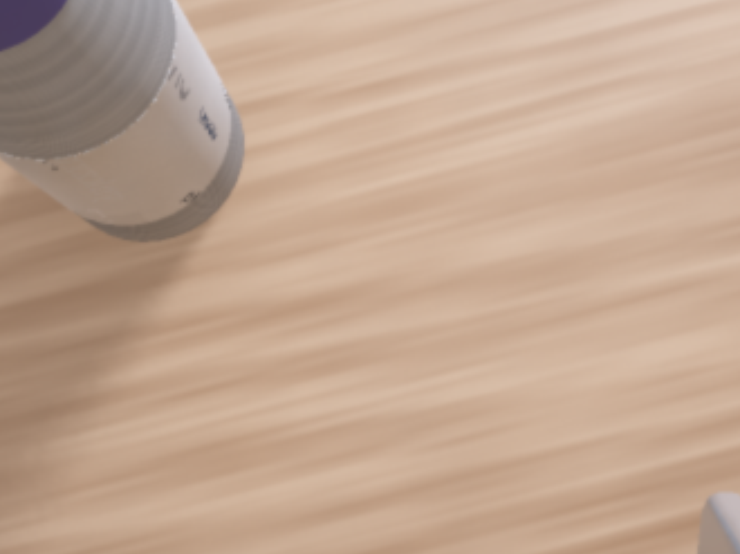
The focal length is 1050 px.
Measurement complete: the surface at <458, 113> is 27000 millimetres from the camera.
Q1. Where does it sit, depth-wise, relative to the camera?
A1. About 235 millimetres, going by the photo. Is 27000 millimetres a typo?

